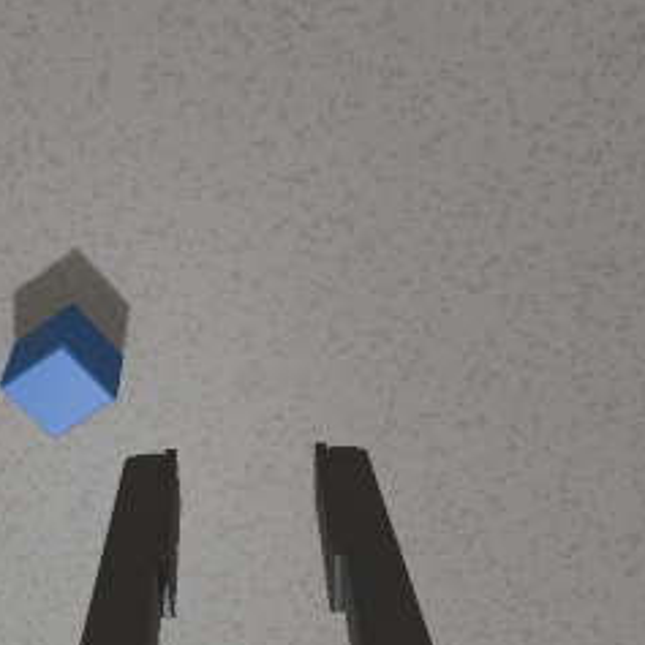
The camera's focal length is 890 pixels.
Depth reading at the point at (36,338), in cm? 33.6
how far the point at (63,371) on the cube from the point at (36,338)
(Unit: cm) 2.4
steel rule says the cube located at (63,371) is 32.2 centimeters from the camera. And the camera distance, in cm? 32.2
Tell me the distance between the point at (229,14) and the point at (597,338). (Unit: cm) 20
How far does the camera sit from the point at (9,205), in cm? 31.8
